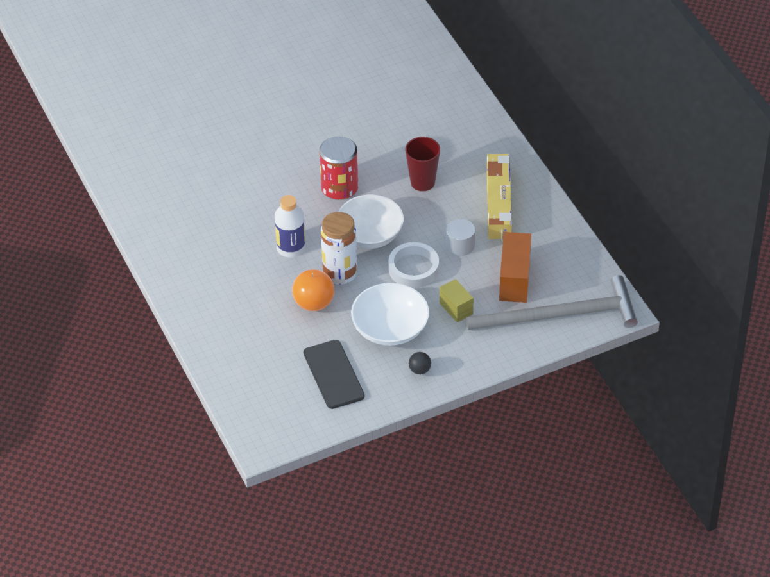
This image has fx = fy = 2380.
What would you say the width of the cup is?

0.06m or so.

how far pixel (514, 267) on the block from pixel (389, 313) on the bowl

approx 0.25m

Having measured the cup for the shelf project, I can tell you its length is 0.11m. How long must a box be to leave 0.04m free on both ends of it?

It works out to 0.19m.

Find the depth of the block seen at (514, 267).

It's 4.56m away.

